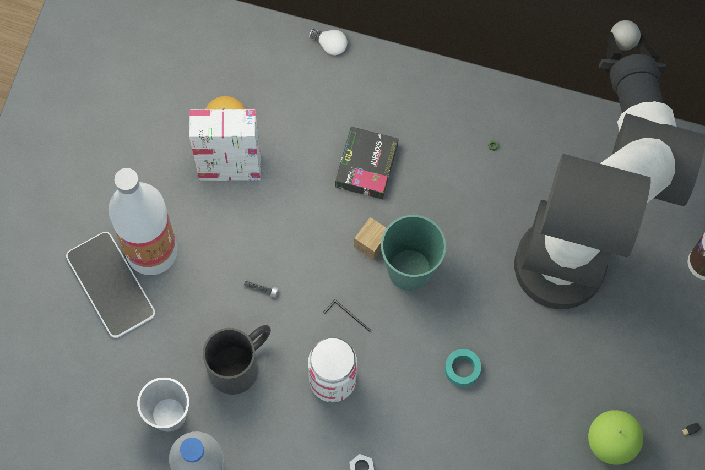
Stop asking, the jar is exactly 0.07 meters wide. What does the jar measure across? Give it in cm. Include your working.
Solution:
True span = 7.0 cm (from the question)
So the width is 7.0 cm.
